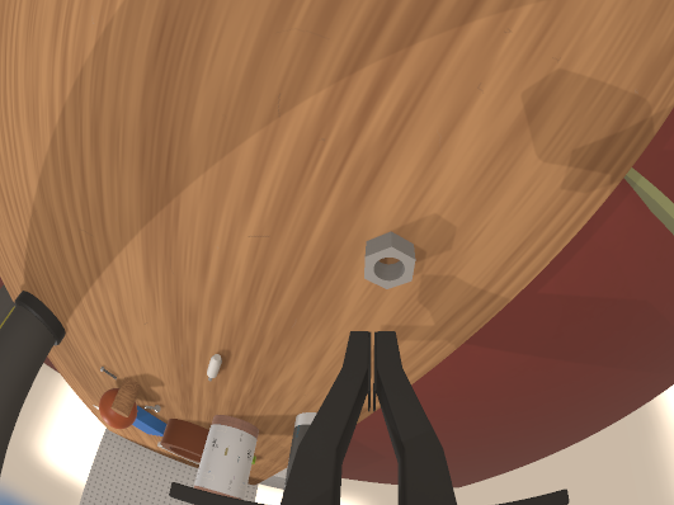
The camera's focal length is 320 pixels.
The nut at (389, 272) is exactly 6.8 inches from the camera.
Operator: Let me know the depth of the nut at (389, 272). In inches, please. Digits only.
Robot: 6.8
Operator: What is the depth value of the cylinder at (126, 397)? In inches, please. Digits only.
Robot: 13.3
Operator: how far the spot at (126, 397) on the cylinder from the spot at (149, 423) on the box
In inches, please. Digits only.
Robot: 6.3
